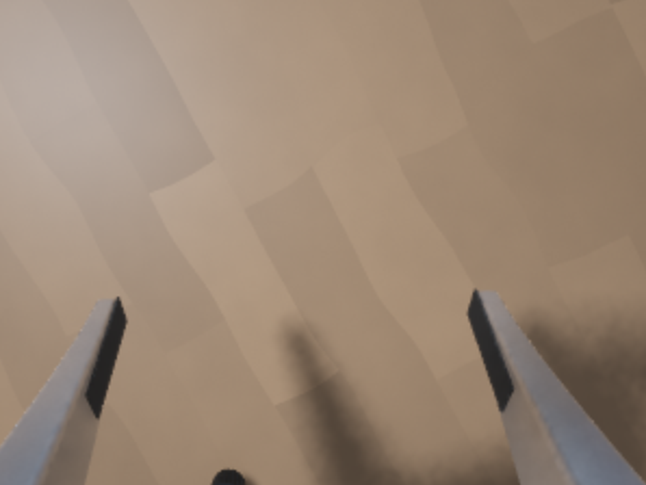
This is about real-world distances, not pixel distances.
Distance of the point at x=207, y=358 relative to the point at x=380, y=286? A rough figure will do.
8 cm

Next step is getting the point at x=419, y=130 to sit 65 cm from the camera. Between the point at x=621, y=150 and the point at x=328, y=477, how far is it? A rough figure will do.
19 cm

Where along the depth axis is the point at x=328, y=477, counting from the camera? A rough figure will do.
24 cm

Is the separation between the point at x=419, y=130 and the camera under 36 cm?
yes

